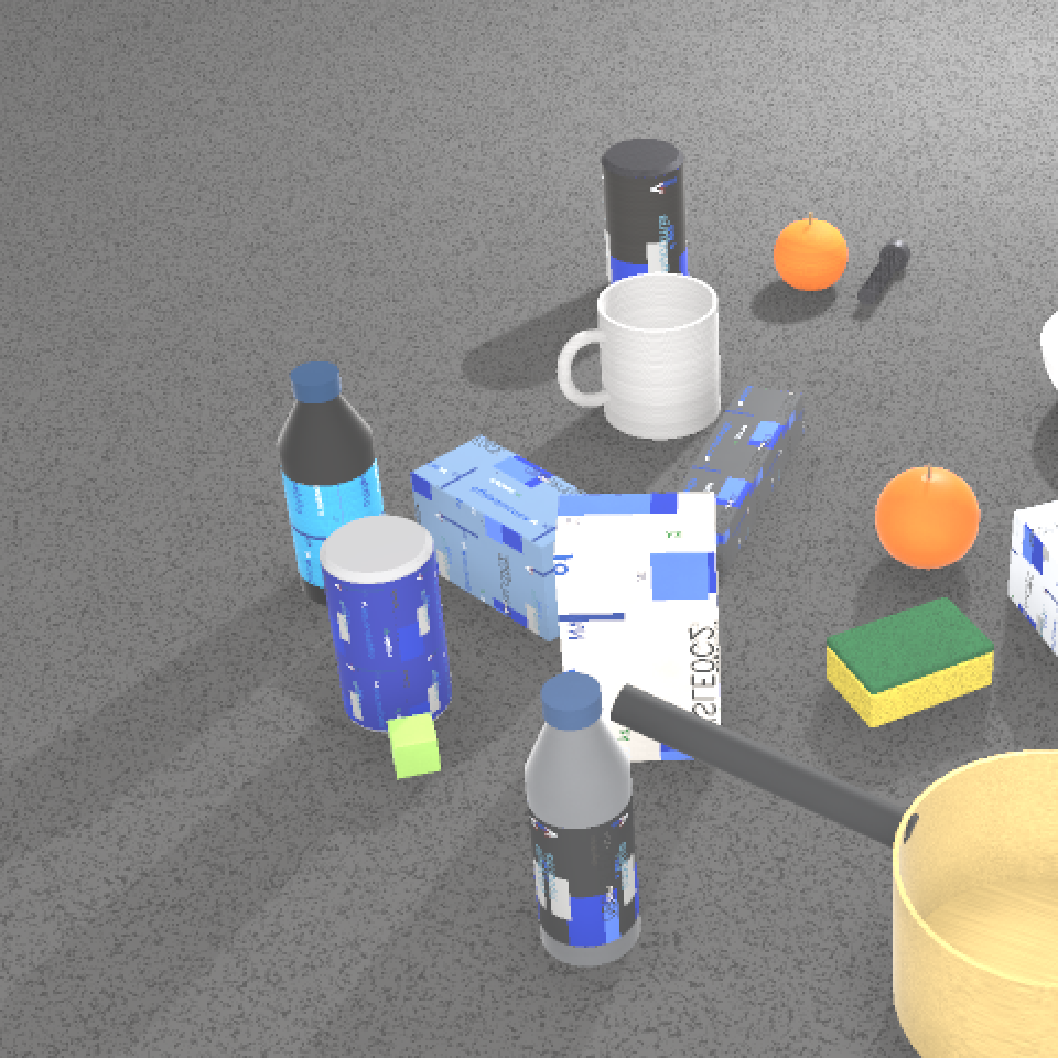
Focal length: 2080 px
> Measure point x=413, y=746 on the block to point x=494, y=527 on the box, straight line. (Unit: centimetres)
Roughly 16.6 centimetres
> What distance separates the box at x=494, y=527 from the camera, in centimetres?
Roughly 132.7 centimetres
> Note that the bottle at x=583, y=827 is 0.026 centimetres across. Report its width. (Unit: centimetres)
0.026 centimetres can't be right. It looks like about 5.3 centimetres.
